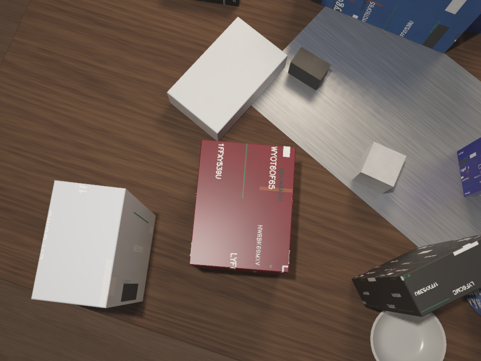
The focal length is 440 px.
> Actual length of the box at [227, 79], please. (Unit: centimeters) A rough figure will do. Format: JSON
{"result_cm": 14}
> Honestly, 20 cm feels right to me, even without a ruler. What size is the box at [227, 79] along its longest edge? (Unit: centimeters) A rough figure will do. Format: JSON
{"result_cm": 14}
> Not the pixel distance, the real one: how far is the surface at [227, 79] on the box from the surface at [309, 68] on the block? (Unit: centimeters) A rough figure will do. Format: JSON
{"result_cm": 10}
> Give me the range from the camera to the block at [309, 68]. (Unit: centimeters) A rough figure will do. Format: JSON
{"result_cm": 54}
